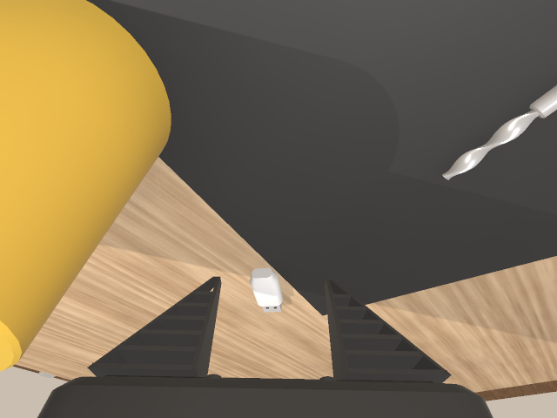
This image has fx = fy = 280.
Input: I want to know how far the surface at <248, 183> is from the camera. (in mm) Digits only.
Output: 123
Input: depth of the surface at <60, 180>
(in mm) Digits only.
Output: 53
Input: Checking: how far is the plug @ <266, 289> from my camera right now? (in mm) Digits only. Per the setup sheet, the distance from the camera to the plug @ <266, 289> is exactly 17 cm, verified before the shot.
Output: 170
